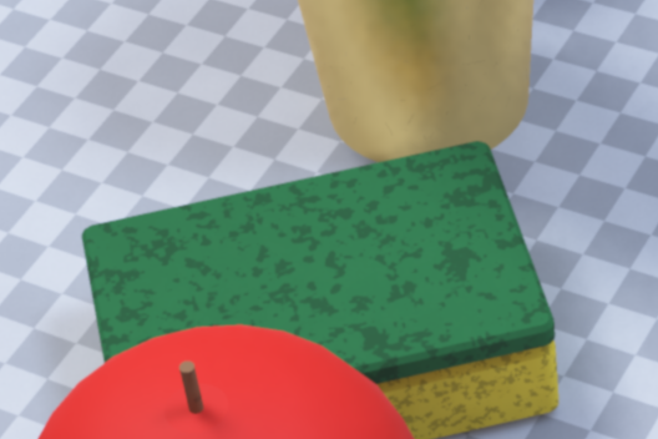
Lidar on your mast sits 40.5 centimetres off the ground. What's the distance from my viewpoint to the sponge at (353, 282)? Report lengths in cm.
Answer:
45.6 centimetres
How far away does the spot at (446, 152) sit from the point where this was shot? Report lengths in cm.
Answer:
47.9 centimetres
